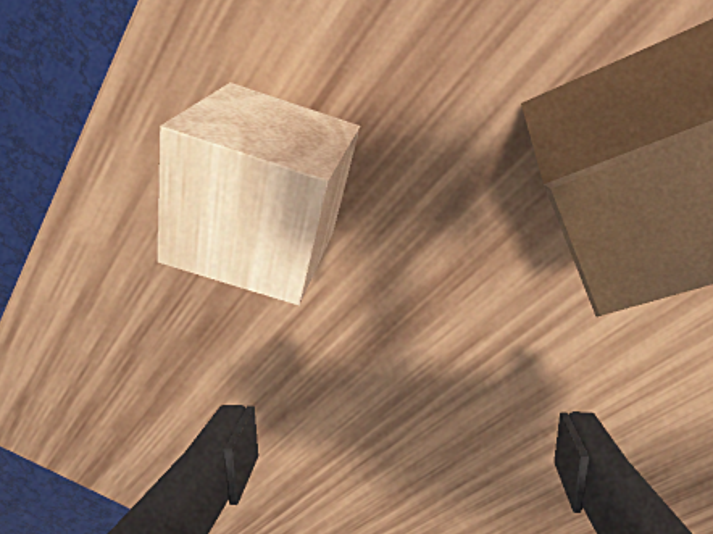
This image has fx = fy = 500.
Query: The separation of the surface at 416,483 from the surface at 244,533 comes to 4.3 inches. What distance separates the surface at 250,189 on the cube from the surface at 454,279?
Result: Around 3 inches.
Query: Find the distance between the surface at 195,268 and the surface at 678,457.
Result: Around 7.5 inches.
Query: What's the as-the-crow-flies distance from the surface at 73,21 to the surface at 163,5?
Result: Around 35.4 inches.
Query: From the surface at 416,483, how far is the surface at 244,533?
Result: 4.3 inches.
